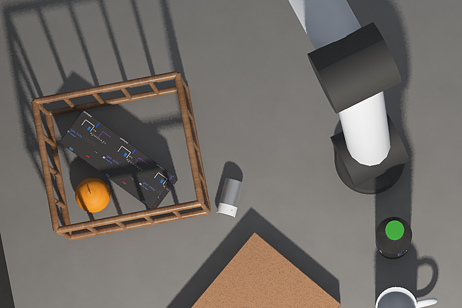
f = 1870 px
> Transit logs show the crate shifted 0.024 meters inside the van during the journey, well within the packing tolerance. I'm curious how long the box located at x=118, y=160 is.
approximately 0.2 meters
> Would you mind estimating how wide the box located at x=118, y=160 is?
approximately 0.07 meters
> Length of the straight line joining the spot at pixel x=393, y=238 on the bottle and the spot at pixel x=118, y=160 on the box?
approximately 0.51 meters
